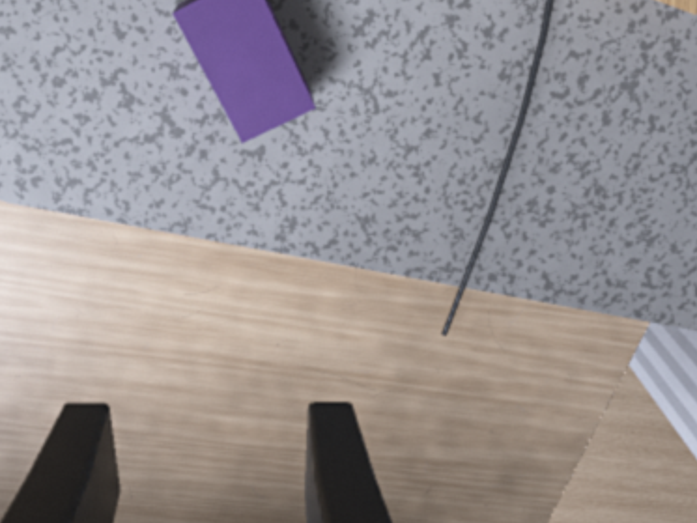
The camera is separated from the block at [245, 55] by 0.33 m.
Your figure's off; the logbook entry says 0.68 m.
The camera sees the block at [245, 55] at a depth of 0.68 m.
